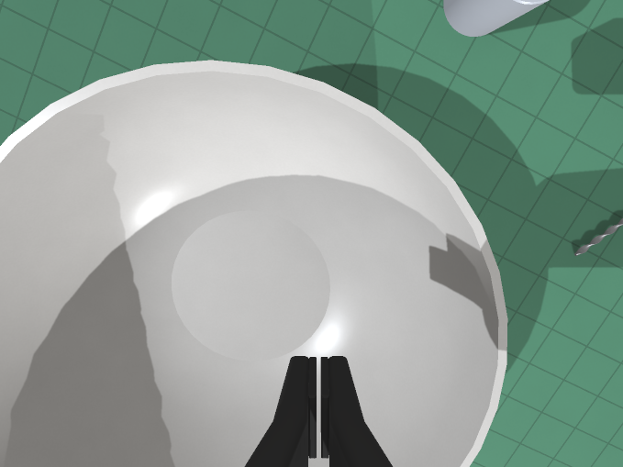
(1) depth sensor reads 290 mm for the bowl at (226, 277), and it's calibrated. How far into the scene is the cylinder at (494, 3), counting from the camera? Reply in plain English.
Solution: 204 mm from the camera.
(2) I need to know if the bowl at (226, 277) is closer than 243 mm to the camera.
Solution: No.
